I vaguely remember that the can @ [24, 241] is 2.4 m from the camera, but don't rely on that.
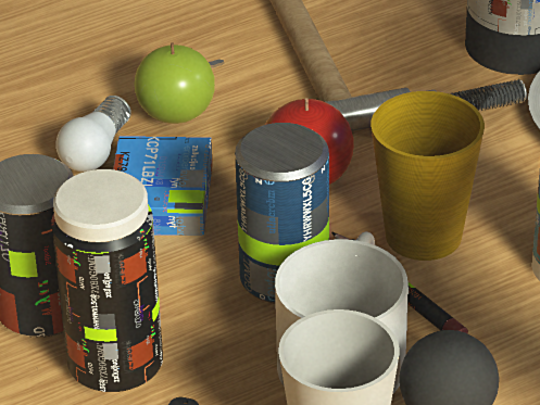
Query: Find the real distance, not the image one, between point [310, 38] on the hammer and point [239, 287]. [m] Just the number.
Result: 0.29
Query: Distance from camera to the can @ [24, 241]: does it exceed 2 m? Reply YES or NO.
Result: NO
